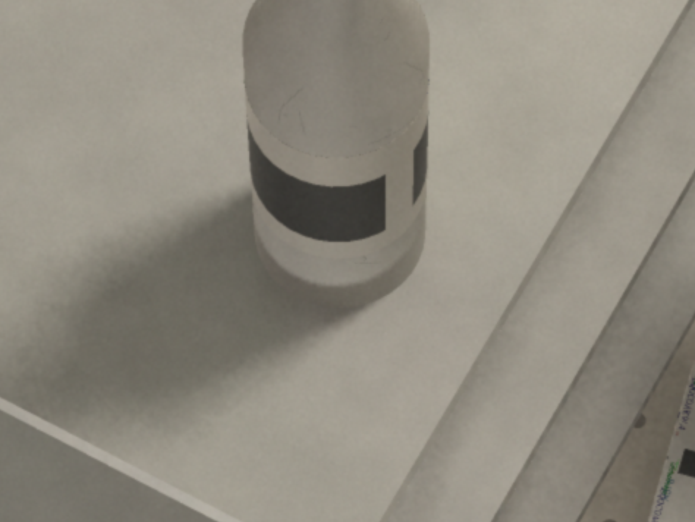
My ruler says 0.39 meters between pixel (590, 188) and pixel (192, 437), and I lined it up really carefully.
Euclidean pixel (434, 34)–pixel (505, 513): 0.49 meters
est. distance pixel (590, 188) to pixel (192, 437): 0.39 meters
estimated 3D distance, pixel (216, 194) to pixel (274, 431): 0.12 meters
